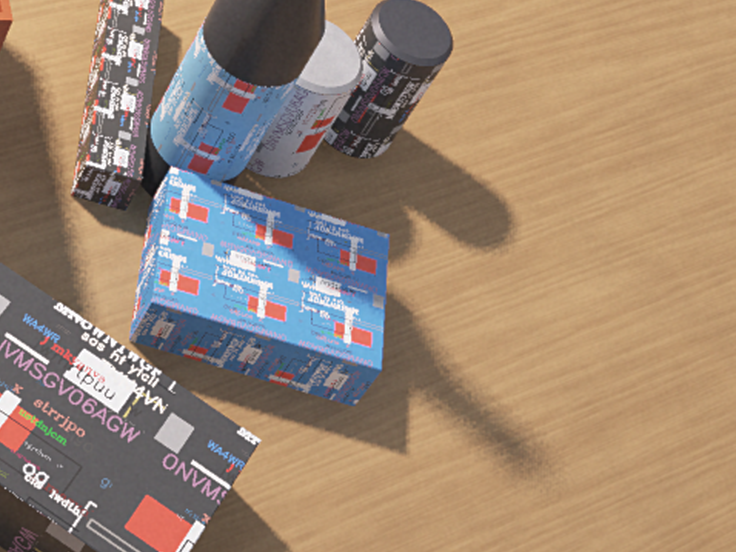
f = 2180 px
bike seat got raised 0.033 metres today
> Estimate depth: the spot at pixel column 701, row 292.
1.7 metres.
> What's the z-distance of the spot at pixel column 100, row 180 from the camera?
1.5 metres.
